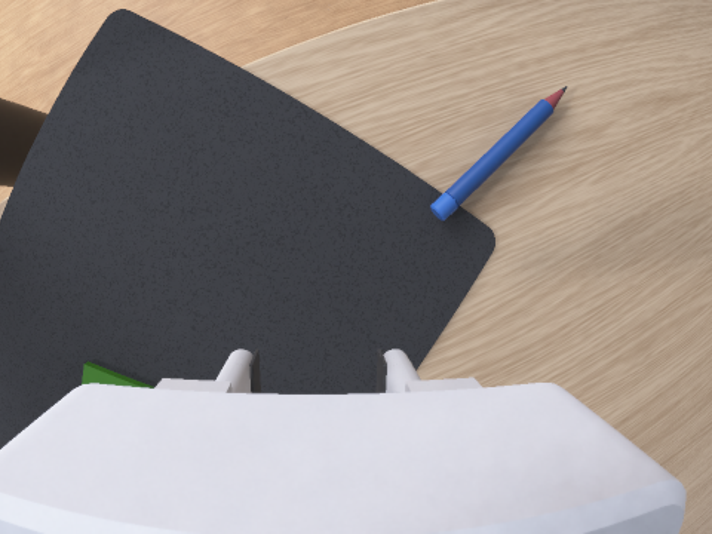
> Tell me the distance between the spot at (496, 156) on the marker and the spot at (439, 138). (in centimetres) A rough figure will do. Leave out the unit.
4
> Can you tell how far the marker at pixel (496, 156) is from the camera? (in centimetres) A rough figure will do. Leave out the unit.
24
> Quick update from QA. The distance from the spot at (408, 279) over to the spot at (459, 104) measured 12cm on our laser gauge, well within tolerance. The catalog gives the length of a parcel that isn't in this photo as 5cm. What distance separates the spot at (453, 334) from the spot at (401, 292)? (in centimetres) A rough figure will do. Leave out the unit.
5
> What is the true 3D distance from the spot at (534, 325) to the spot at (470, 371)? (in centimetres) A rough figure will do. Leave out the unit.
6
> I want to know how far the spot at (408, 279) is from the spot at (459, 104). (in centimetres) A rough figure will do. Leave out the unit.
12
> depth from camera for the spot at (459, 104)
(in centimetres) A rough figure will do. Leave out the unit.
26
